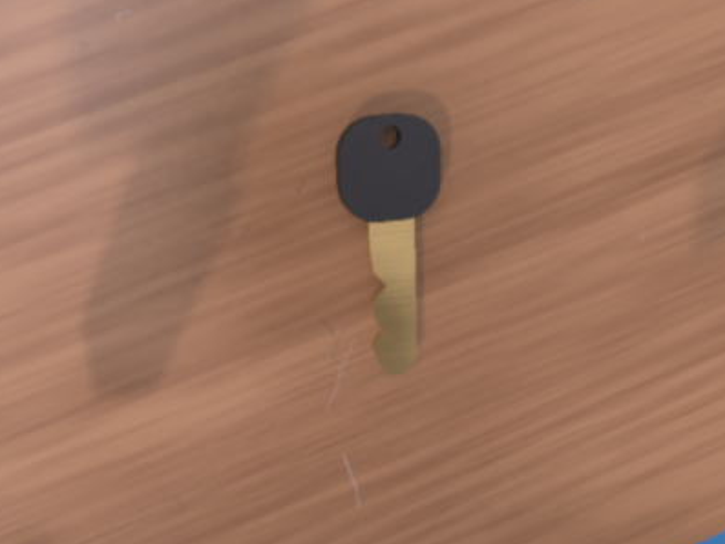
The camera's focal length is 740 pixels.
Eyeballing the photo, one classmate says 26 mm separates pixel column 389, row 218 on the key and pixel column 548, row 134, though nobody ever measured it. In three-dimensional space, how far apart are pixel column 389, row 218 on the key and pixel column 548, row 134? around 33 mm
